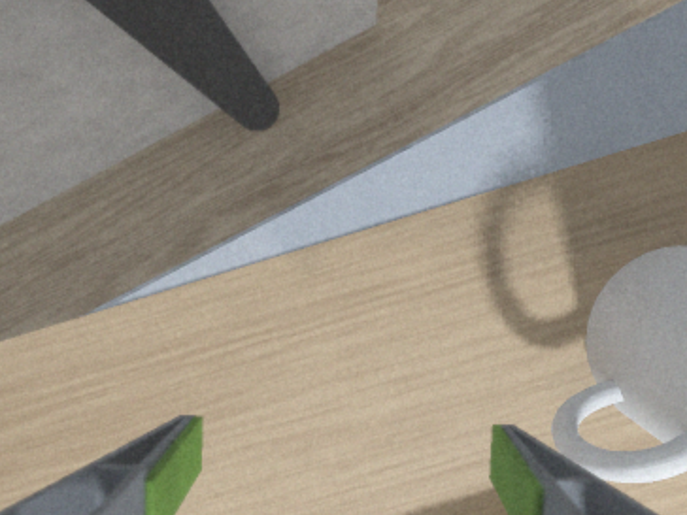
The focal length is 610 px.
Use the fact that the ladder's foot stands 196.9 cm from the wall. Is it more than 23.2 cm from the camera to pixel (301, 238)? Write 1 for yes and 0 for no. 1
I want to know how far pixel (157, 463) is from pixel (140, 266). Approx. 119.5 cm.
